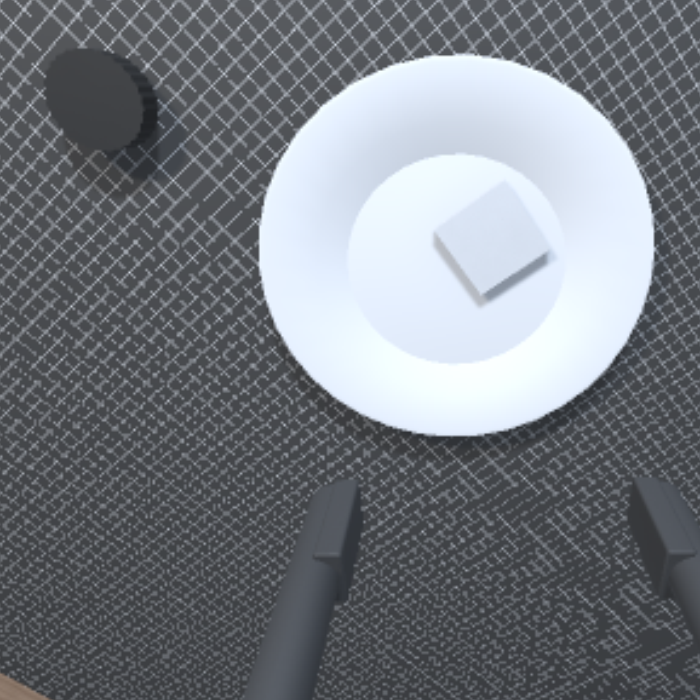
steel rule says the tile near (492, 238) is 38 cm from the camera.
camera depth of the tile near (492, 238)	38 cm
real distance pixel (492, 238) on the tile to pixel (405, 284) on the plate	8.2 cm
